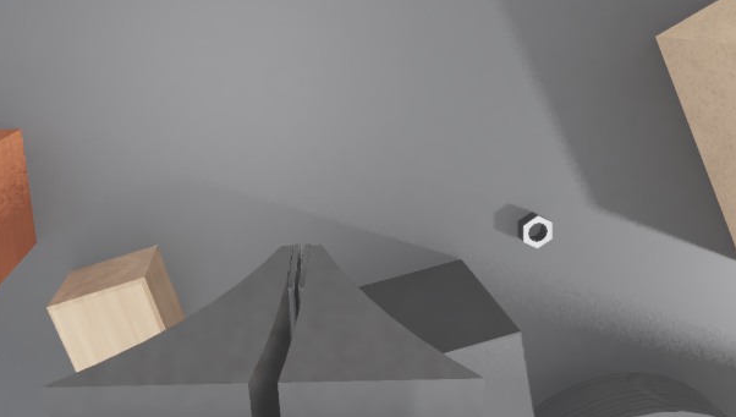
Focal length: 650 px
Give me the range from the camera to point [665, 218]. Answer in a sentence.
The z-distance from the camera to point [665, 218] is 22.5 cm.

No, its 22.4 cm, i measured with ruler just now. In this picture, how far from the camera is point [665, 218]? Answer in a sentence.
Point [665, 218] sits 22.4 cm from the camera.

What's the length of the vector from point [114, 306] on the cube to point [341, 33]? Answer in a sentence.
In the real scene, point [114, 306] on the cube and point [341, 33] are separated by 9.8 cm, point to point.

